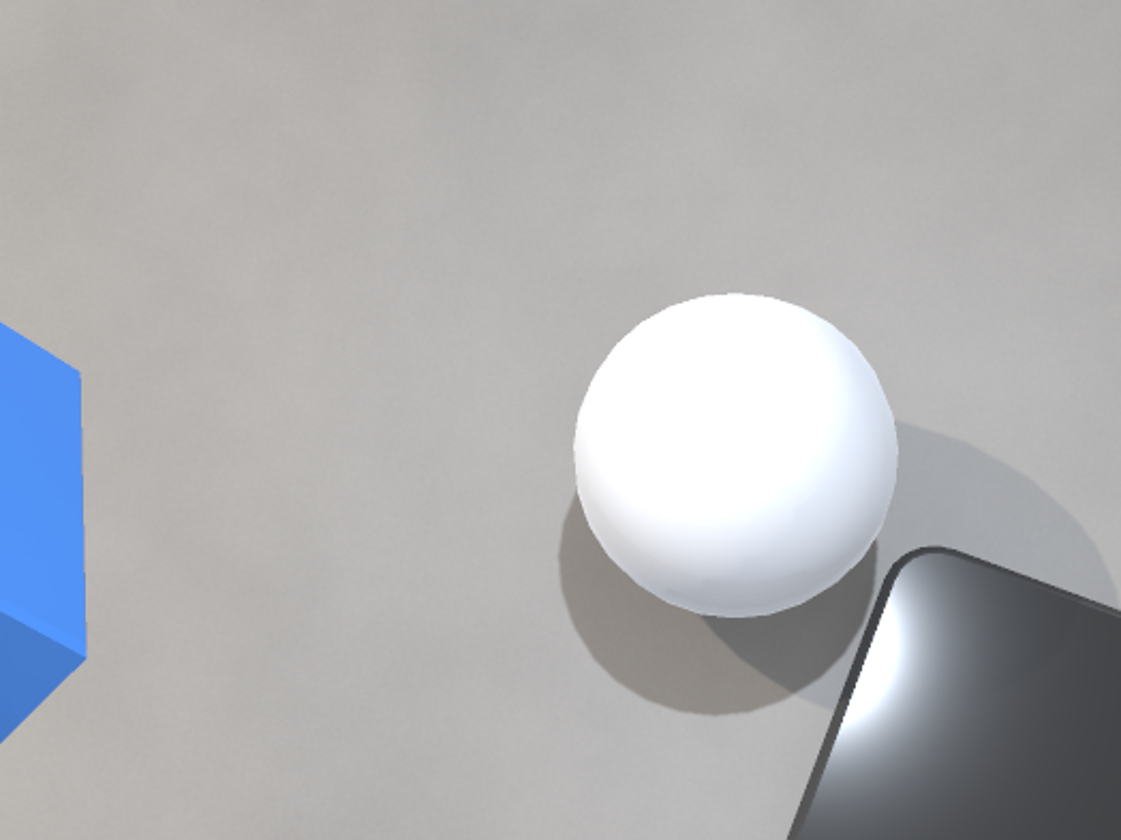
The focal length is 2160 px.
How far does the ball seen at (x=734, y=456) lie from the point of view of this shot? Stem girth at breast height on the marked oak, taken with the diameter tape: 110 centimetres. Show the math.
True span ~ 5.5 cm
Edges: (622, 568), (850, 340)
Apparent span = sqrt((850 - 622)**2 + (568 - 340)**2) = 322 px
Distance = focal length * true span / apparent span = 2160 * 5.5 / 322 = 36.9 cm
